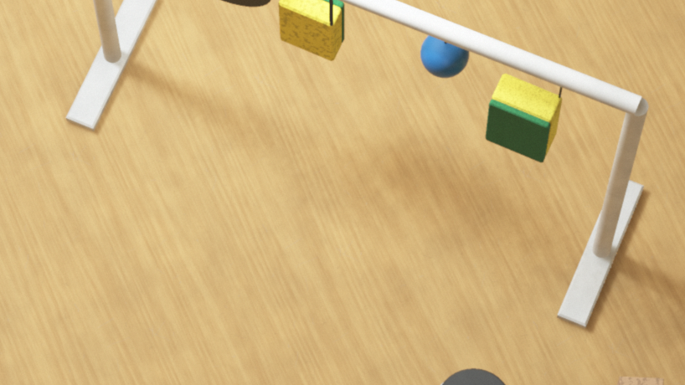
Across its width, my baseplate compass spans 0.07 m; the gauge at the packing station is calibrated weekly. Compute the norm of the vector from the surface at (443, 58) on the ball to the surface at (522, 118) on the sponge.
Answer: ~0.09 m
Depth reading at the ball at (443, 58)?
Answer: ~2.62 m
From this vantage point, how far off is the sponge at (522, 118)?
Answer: ~2.62 m
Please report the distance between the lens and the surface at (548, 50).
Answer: ~3.02 m
